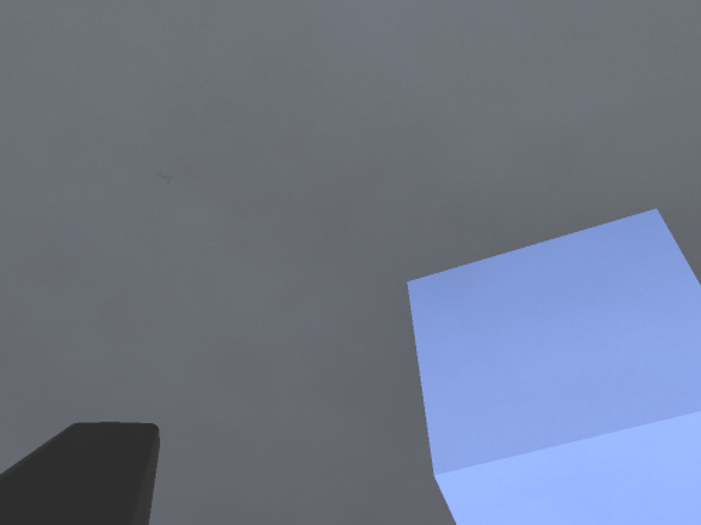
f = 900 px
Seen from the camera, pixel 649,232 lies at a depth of 20 centimeters.
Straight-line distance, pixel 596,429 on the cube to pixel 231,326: 10 centimeters.
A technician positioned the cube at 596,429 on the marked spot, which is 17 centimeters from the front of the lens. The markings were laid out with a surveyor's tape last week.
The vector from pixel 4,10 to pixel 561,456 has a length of 14 centimeters.
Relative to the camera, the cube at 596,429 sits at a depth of 17 centimeters.
